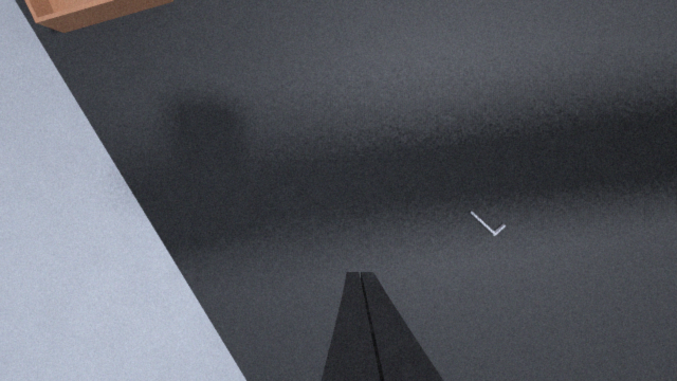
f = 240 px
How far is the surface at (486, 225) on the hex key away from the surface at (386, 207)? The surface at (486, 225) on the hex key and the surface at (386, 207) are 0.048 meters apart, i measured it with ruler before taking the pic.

0.048 meters

